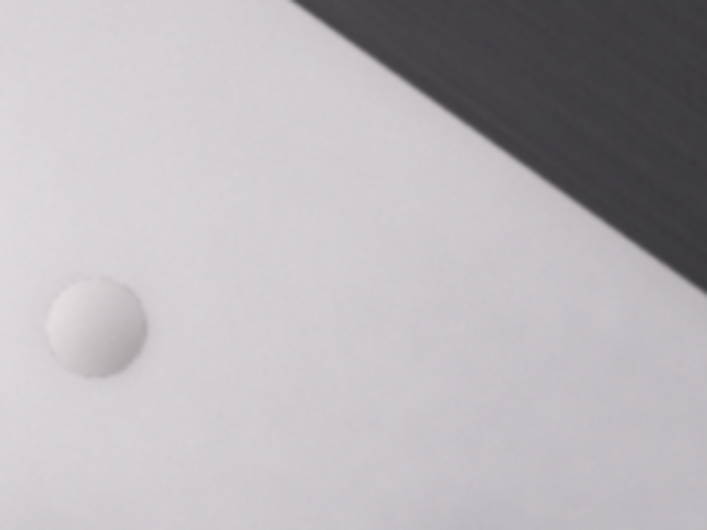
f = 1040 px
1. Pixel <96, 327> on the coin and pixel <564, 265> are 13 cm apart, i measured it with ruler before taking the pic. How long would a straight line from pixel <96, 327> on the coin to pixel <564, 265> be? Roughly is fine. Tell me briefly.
Pixel <96, 327> on the coin and pixel <564, 265> are 13 cm apart.
